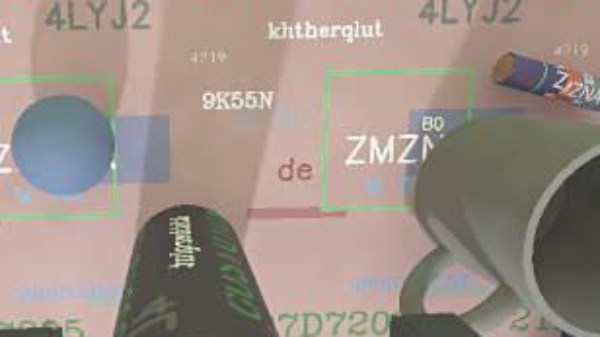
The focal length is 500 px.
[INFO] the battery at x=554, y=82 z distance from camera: 25 cm
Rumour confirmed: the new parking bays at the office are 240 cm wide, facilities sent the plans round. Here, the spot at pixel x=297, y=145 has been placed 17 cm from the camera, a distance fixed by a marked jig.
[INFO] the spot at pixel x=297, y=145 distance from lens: 17 cm
